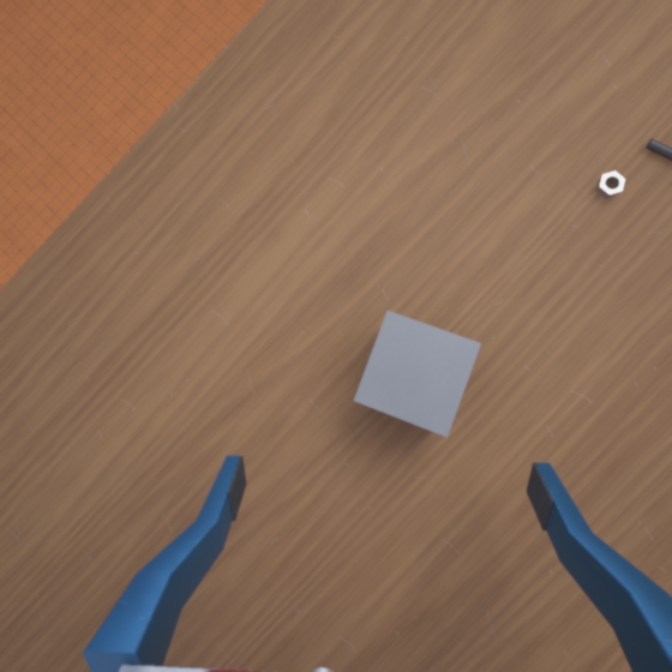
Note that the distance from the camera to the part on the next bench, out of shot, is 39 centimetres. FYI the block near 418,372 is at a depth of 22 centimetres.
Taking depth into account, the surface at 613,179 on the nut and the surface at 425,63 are 13.6 centimetres apart.
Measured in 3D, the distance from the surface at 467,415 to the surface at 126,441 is 21.3 centimetres.
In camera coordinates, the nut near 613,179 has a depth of 26.1 centimetres.
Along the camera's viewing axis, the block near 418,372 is 22 centimetres out.
